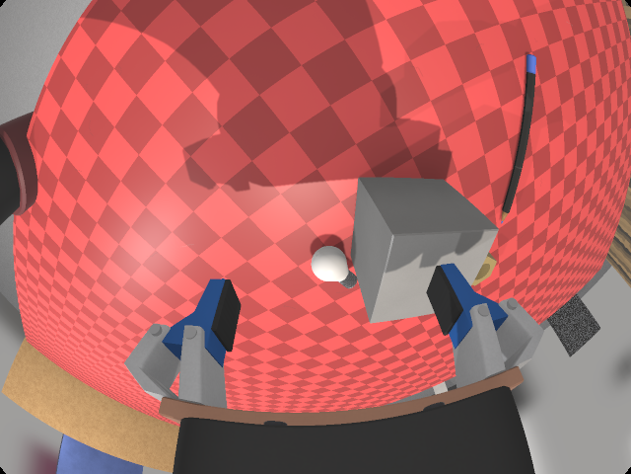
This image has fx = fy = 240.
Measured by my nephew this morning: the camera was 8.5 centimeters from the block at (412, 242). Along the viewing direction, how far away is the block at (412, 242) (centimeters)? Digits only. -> 8.5
